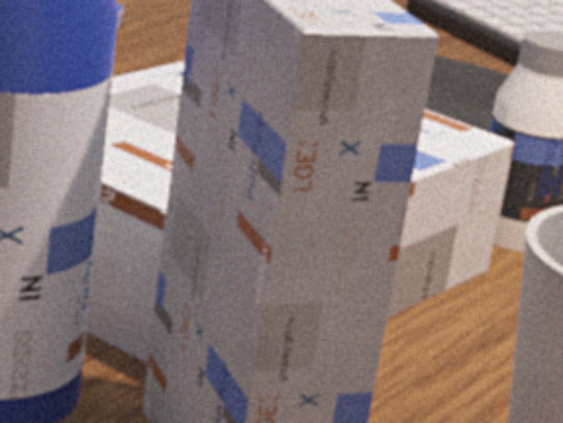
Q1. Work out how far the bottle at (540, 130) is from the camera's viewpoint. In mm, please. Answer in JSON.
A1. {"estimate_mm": 761}

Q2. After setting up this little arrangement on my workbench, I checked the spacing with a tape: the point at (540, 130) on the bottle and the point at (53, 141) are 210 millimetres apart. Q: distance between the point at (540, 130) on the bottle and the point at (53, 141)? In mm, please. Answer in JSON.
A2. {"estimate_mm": 210}

